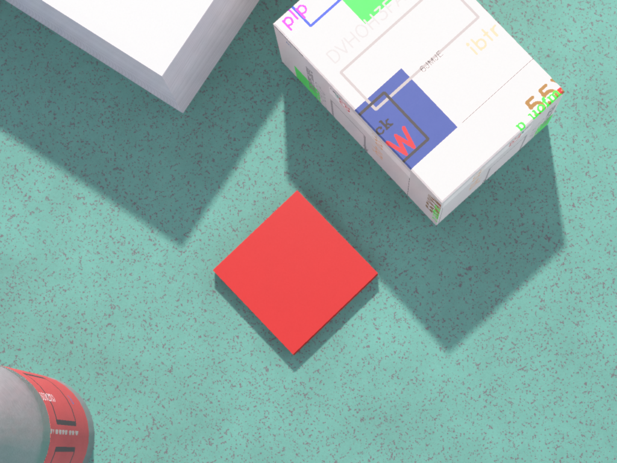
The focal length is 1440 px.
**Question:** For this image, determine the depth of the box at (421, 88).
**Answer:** The depth at the box at (421, 88) is 26.5 inches.

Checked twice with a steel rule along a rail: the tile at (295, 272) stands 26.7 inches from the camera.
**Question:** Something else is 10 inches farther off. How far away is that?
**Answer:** It works out to 36.7 inches.

